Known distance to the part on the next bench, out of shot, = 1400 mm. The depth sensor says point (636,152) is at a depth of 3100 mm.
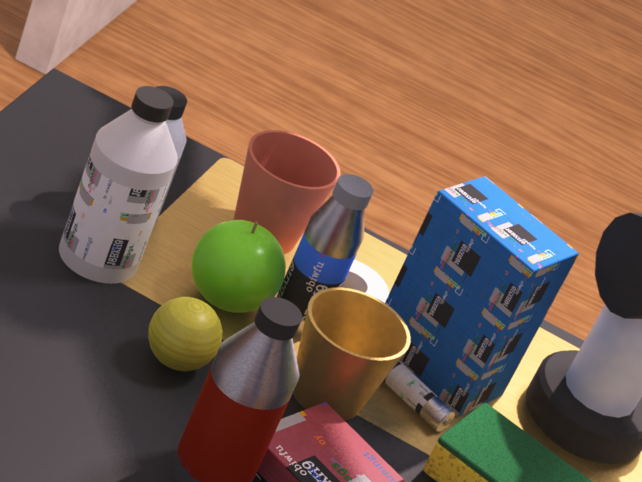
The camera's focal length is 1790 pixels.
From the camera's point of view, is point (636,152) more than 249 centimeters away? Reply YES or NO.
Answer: YES
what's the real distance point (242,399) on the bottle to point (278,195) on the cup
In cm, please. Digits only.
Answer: 29
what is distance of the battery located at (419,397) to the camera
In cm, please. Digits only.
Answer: 131
